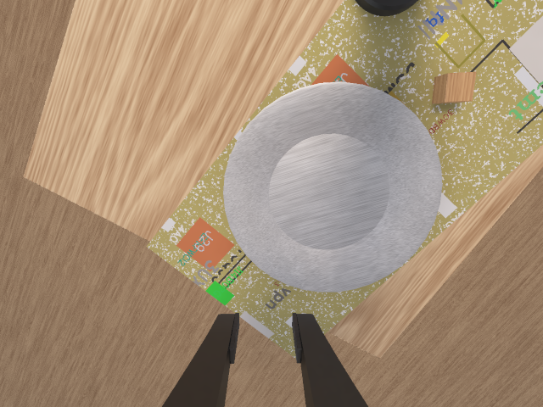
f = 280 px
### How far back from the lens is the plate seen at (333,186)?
Roughly 364 mm

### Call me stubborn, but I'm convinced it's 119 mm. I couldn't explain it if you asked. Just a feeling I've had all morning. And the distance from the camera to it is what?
Roughly 364 mm

